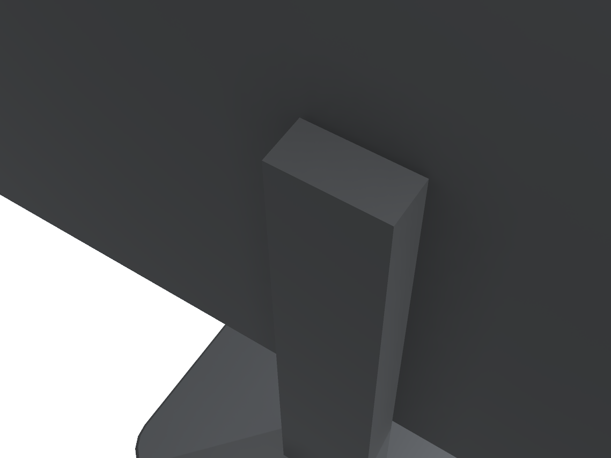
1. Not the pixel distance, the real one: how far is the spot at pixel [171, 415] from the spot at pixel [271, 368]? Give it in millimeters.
approximately 68 millimeters
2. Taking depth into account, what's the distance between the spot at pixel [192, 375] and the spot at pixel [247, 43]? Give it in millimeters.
approximately 300 millimeters
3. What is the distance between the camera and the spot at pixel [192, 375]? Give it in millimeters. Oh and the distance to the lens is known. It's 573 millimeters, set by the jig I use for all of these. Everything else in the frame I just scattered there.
573 millimeters
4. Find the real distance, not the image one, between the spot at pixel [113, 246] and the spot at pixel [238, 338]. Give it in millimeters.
approximately 104 millimeters
